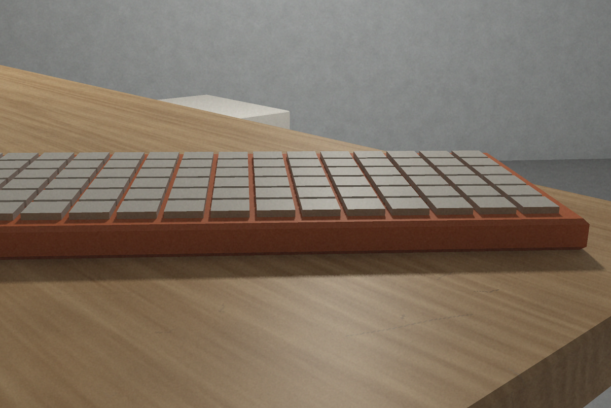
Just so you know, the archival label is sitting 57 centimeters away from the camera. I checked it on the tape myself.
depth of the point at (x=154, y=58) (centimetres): 348
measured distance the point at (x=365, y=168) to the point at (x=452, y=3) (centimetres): 345
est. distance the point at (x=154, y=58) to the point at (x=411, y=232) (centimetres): 335.4
